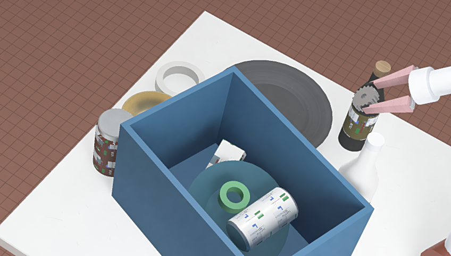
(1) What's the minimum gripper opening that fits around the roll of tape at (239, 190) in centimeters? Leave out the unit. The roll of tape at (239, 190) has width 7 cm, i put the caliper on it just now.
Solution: 7
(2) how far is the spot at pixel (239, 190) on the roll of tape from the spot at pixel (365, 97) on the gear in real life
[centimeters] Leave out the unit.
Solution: 39
